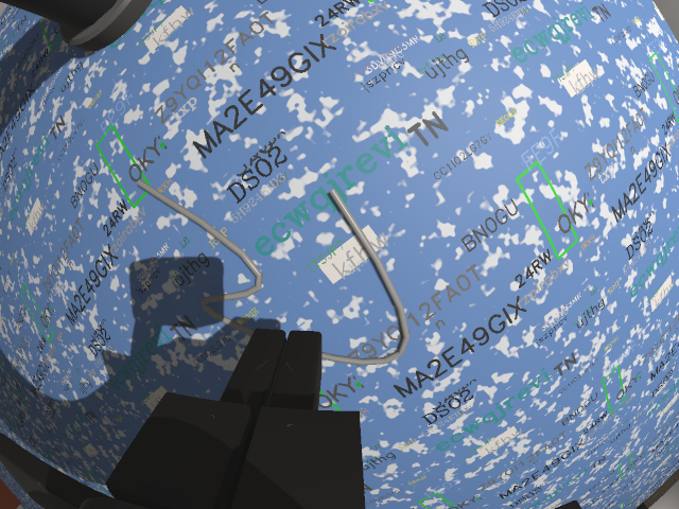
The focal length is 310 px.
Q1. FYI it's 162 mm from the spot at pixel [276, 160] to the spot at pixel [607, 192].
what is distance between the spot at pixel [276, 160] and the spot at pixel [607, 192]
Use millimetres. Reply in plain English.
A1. Using the given value, 162 mm.

